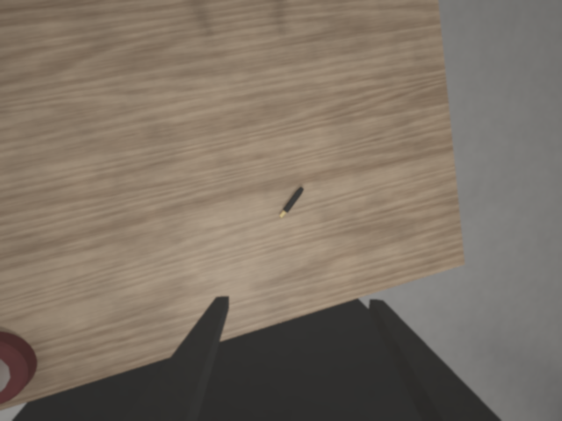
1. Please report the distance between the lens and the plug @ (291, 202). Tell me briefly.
About 38.6 centimetres from the camera.
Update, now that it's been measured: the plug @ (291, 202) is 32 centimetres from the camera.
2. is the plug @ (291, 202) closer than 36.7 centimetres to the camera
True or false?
true
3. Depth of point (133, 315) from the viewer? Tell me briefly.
31.4 centimetres from the camera.
